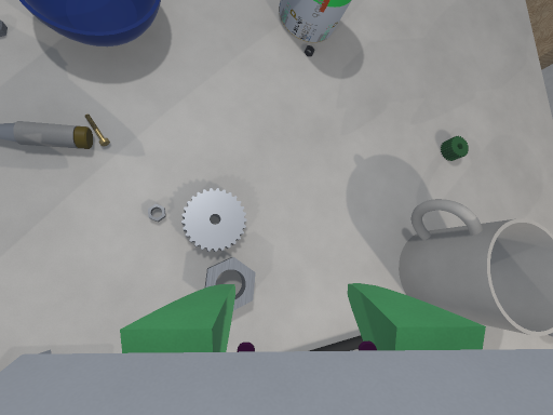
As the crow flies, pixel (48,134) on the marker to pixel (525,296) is 41.6 cm.
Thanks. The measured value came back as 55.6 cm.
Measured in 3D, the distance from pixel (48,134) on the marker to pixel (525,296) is 55.6 cm.
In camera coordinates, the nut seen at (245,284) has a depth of 31.5 cm.
